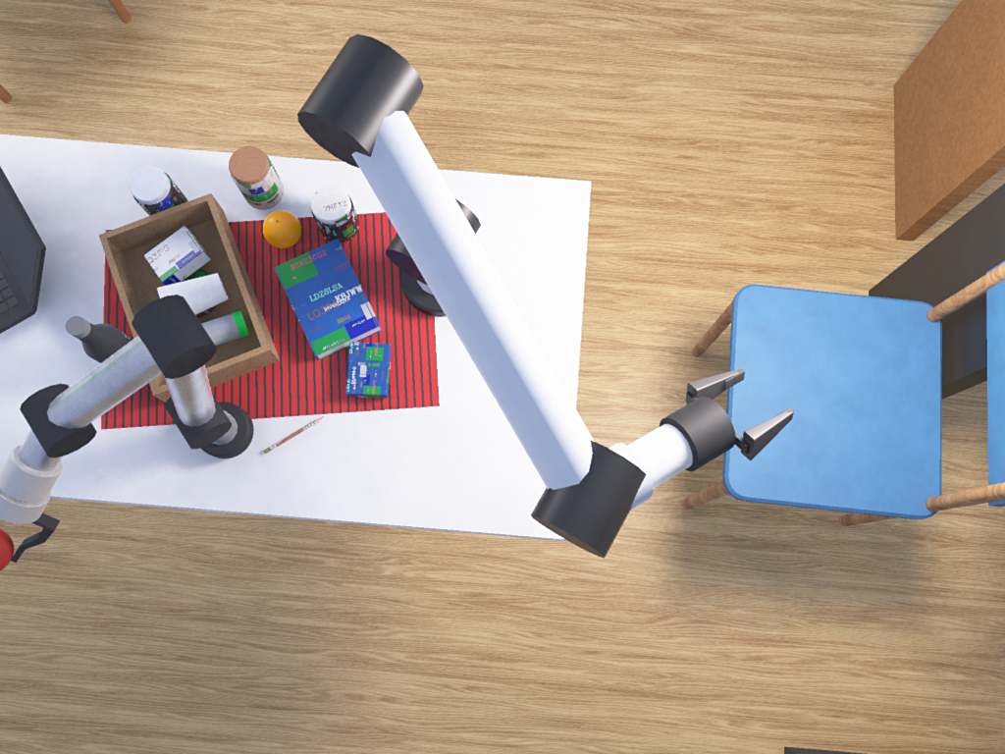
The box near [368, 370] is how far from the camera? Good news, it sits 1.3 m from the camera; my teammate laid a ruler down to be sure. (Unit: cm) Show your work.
Depth ≈ 130.0 cm (given)
There's nothing to calculate: the depth is 130.0 cm.
